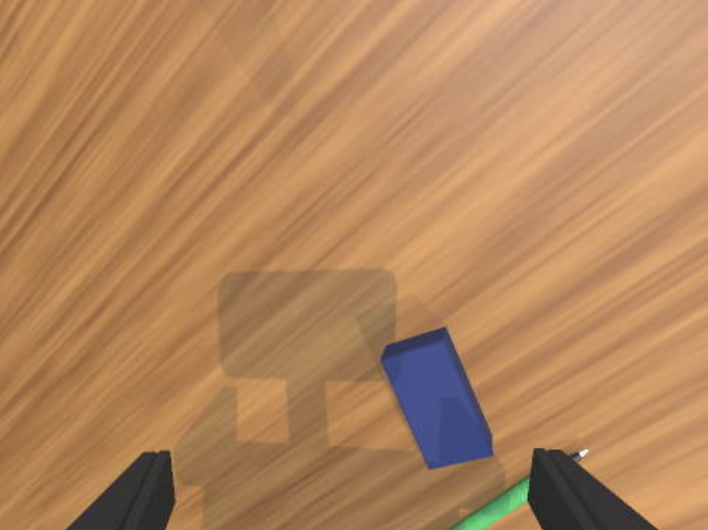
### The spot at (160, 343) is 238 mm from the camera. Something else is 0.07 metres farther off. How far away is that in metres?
That comes to 0.308 metres.

